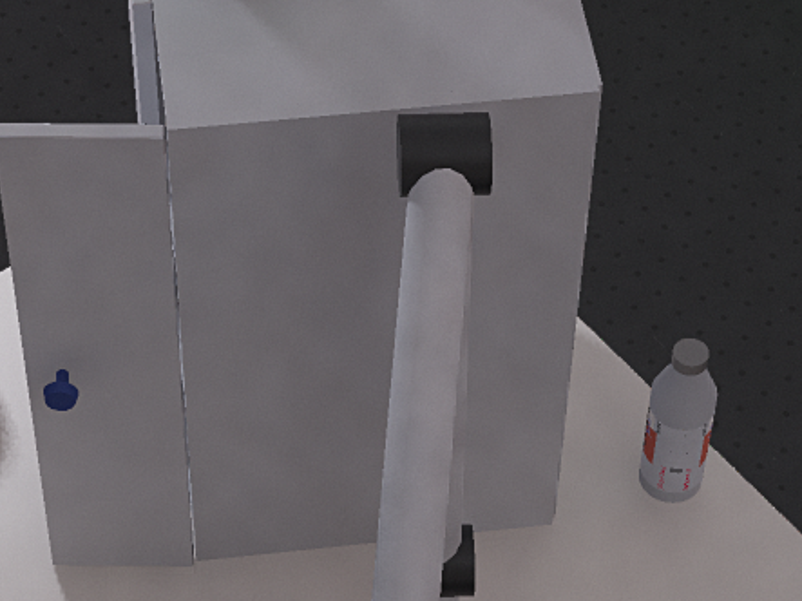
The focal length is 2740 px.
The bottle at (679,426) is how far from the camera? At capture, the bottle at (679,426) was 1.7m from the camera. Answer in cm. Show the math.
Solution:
Distance ≈ 170.0 cm (your figure)
No estimate is needed, so the answer is 170.0 cm.
